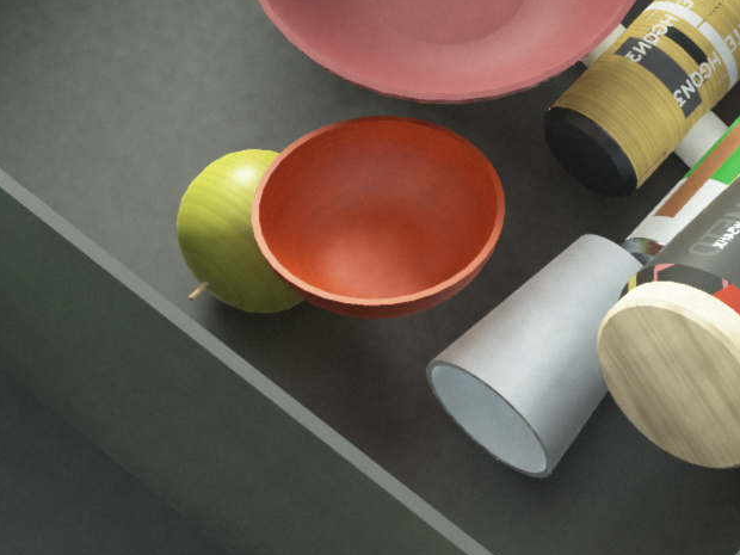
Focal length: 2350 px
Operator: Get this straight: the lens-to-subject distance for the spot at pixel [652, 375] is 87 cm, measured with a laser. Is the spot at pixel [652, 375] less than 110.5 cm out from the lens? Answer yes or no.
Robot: Yes.
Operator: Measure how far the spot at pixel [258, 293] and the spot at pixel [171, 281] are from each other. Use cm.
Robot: 6.8 cm.
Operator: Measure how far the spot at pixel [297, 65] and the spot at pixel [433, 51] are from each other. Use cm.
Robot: 11.9 cm.
